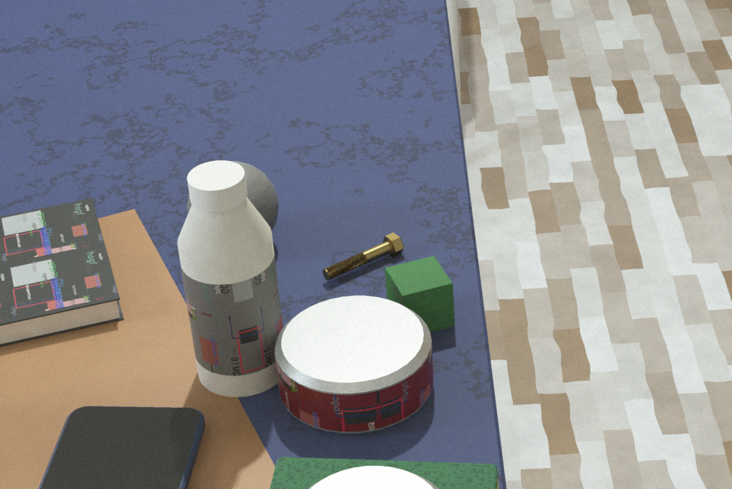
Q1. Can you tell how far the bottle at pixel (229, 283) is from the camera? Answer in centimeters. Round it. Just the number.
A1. 83

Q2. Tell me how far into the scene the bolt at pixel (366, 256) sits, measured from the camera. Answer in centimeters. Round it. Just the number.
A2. 96

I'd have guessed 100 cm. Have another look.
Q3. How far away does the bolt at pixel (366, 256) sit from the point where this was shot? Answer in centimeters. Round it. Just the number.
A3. 96

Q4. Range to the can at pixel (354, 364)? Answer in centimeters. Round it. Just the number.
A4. 83

